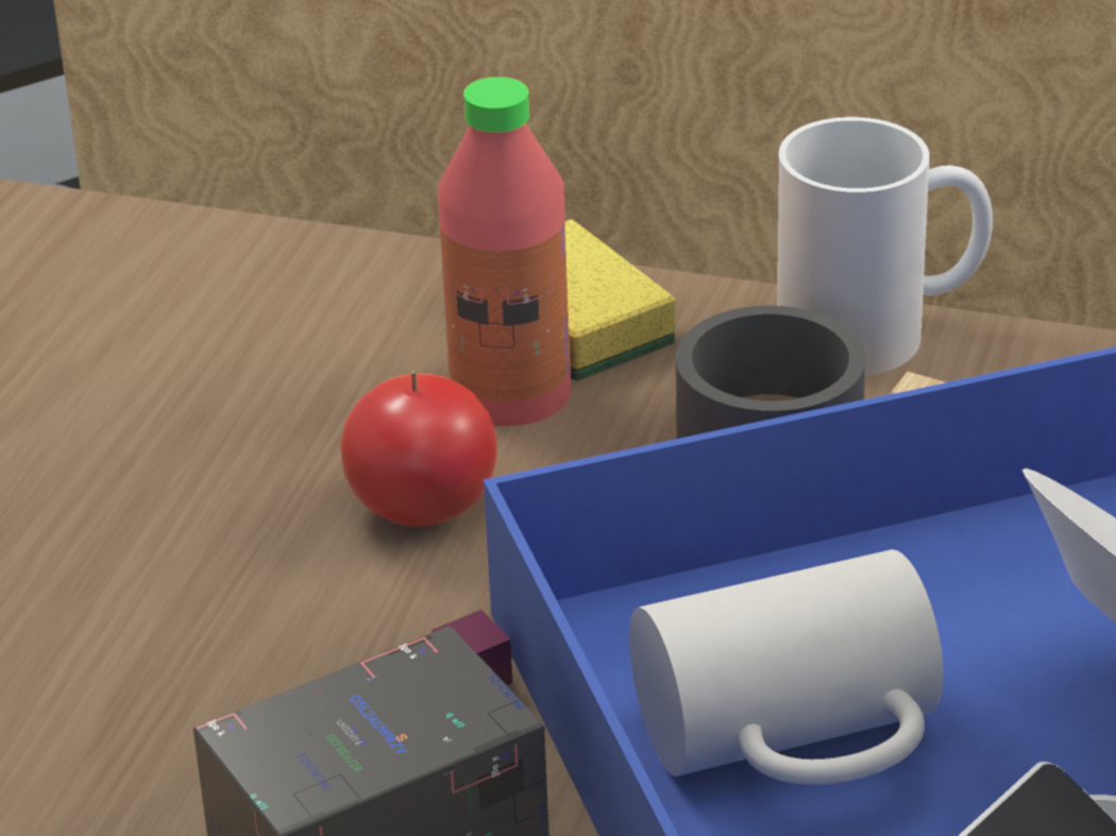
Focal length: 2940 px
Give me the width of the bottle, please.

Looks like 0.06 metres.

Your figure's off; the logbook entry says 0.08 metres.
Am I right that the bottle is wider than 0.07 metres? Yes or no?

Yes

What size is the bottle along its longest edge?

0.24 metres.

